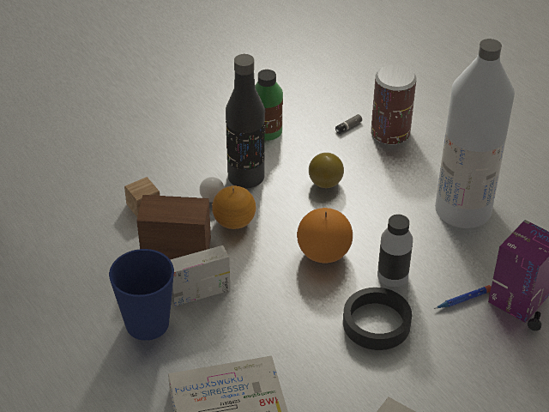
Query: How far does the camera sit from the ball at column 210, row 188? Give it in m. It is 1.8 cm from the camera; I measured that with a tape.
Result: About 1.75 meters, going by the photo. Is 1.8 cm a typo?
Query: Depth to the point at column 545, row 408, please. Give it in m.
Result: About 1.5 meters
